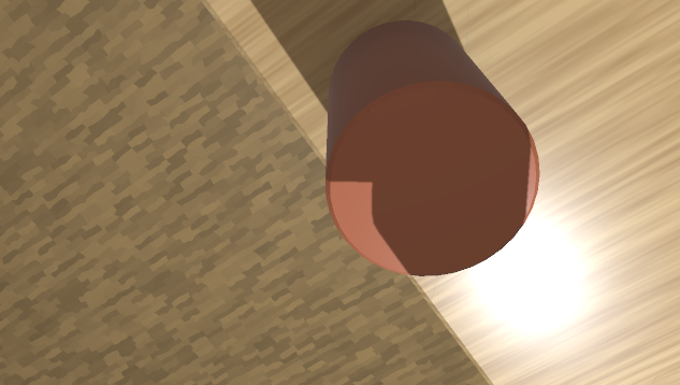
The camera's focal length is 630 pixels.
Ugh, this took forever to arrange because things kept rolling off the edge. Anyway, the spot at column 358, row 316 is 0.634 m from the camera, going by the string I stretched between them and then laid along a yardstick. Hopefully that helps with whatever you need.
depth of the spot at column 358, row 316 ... 0.634 m
